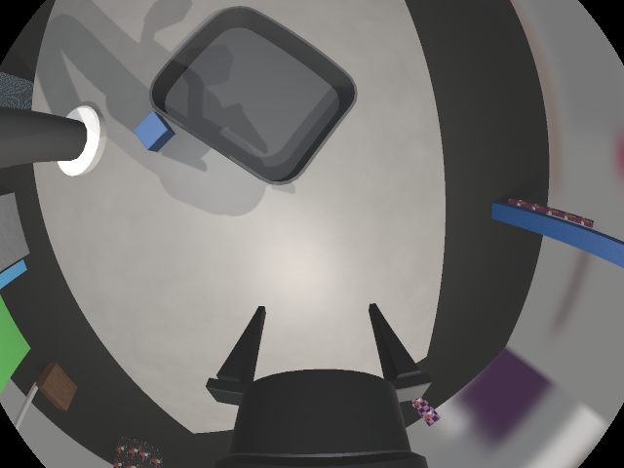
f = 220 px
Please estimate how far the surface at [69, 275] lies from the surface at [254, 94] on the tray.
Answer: 15in
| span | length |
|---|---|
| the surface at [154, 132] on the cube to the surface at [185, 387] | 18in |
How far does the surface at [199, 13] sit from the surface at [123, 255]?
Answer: 14.5in
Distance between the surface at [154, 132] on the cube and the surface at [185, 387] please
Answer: 18in
